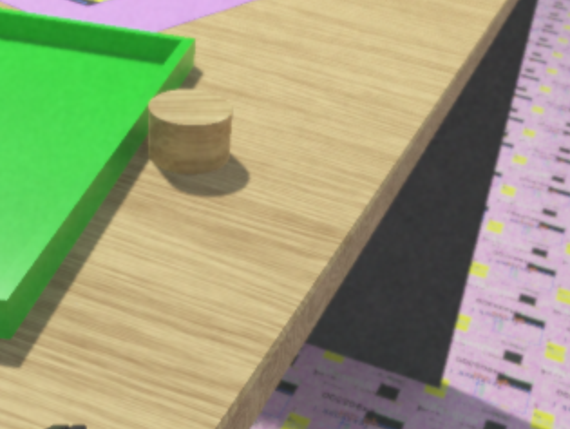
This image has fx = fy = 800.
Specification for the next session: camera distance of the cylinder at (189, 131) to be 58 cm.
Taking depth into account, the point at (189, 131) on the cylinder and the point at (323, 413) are 101 cm apart.
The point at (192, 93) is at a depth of 45 cm.
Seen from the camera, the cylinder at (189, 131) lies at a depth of 42 cm.
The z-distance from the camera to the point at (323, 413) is 135 cm.
